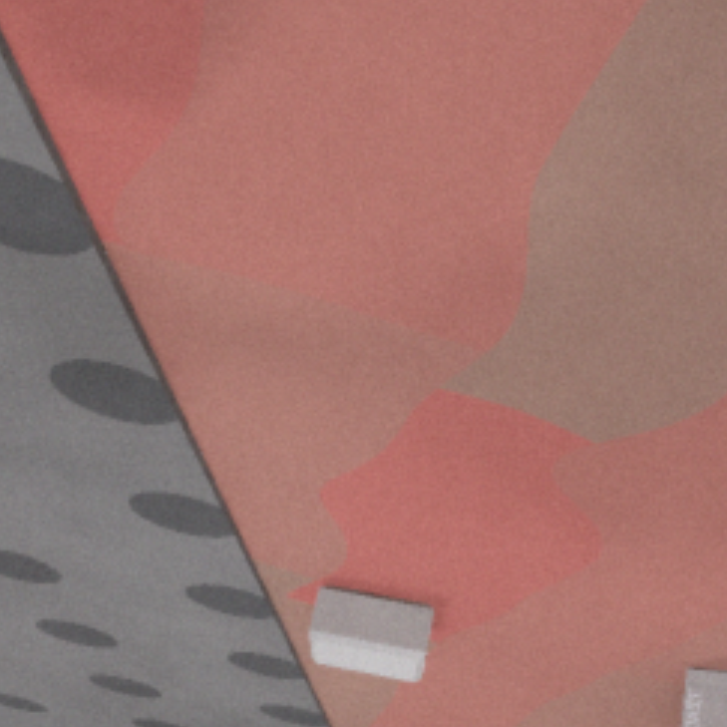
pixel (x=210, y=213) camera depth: 0.161 m.
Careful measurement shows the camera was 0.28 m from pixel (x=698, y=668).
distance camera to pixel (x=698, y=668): 0.28 m.
